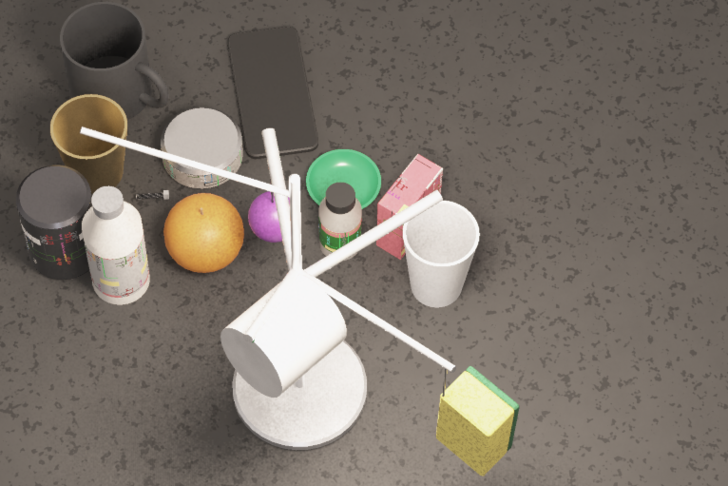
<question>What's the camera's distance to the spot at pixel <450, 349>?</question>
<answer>2.12 m or so.</answer>
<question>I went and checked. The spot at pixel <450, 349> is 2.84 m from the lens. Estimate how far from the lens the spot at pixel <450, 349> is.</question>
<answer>The depth is 2.84 m.</answer>
